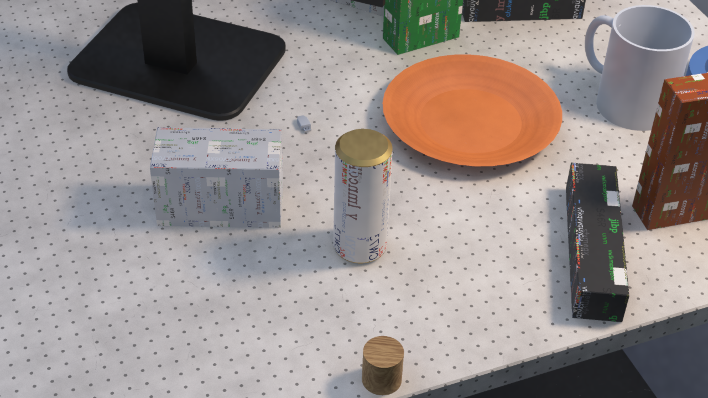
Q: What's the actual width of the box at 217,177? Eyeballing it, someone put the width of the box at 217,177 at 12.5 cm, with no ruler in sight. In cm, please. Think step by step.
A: Depth ≈ 113.7 cm
Edges: (151, 176), (282, 178)
Span in the image = √((282 - 151)² + (178 - 176)²) = 131 px
Focal length ≈ 1170 px
Physical span = depth · span in the image / focal length = 113.7 · 131 / 1170 = 12.7 cm
